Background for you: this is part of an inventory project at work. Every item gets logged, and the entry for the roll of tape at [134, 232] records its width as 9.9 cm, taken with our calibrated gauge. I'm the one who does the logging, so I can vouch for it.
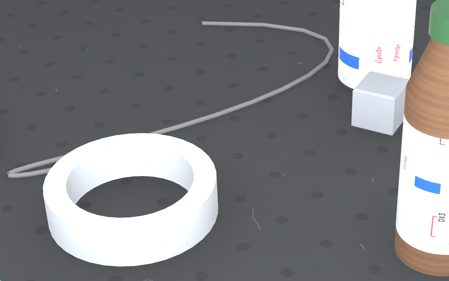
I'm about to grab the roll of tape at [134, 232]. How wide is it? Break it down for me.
True span = 9.9 cm, as given
There's nothing to calculate: the width is 9.9 cm.
